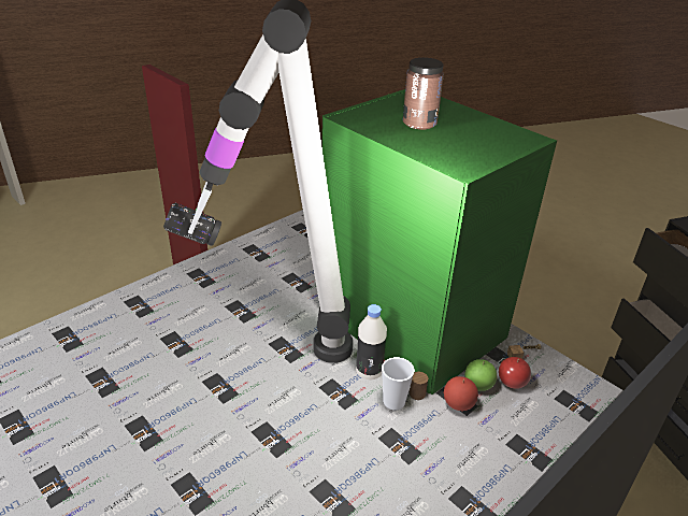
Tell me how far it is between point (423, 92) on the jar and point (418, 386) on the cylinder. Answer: 0.65 m
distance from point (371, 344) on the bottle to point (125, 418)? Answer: 0.57 m
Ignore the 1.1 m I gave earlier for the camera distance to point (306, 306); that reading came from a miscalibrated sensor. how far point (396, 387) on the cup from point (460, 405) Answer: 0.15 m
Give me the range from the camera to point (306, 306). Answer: 1.69 m
